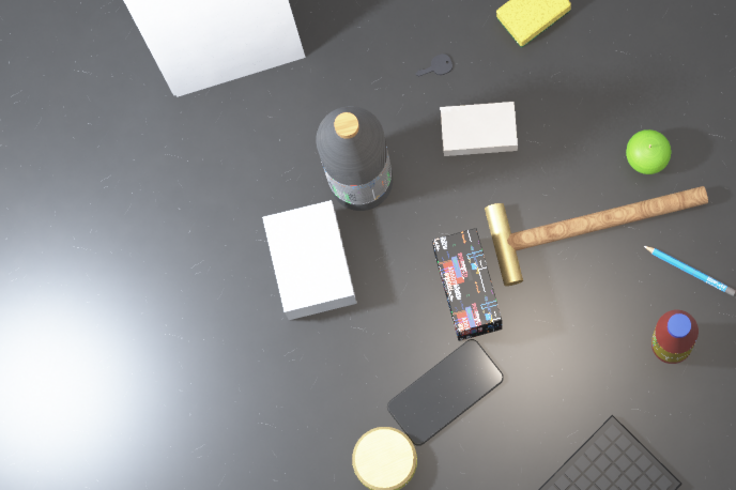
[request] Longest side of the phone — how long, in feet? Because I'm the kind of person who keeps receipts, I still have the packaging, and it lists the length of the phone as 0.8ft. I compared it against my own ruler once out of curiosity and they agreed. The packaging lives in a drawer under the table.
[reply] The stated value is 0.8ft.
